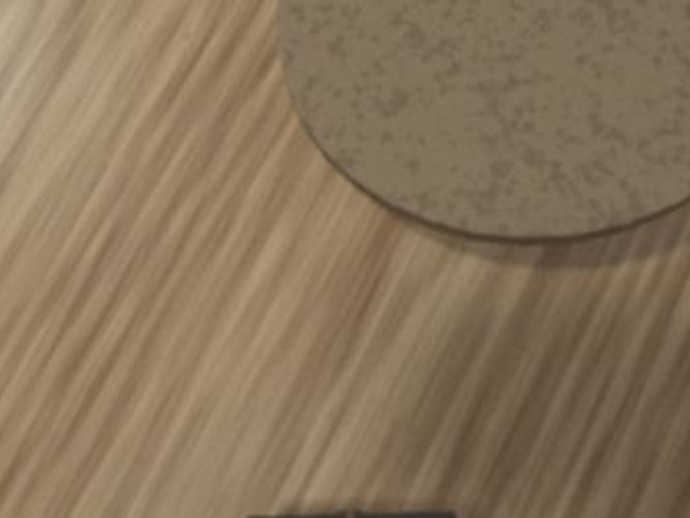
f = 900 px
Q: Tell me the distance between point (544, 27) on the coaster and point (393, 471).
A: around 8.3 centimetres
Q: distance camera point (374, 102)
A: around 16.6 centimetres
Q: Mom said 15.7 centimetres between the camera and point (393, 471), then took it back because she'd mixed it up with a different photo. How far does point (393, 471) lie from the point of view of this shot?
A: around 14.6 centimetres
